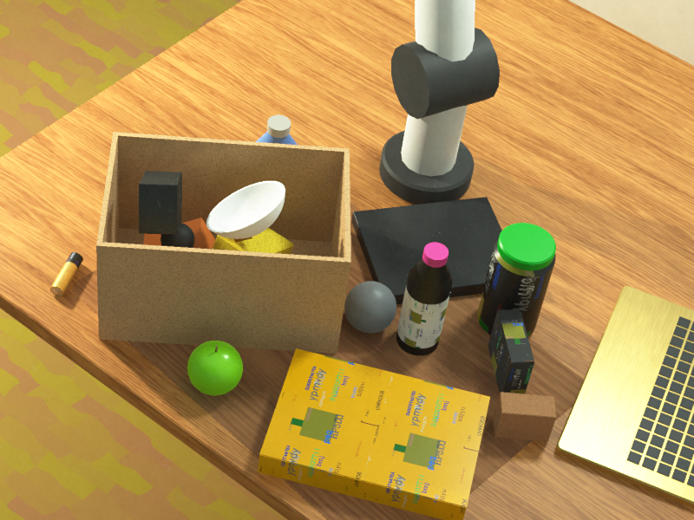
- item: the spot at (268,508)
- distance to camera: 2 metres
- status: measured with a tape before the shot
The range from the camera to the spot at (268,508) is 2 metres.
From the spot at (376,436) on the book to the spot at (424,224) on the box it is 0.32 metres.
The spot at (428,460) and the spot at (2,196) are 0.58 metres apart.
